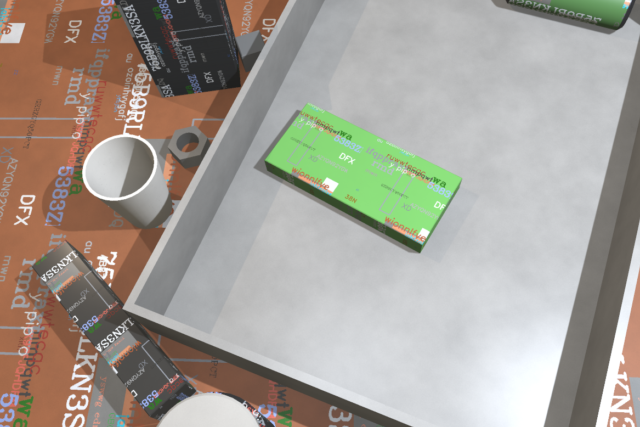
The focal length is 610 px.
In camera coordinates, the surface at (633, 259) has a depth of 52.2cm.
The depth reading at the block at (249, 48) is 70cm.
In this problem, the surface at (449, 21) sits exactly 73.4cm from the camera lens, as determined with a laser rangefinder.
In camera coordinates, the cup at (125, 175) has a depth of 63.3cm.
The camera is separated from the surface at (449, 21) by 73.4cm.
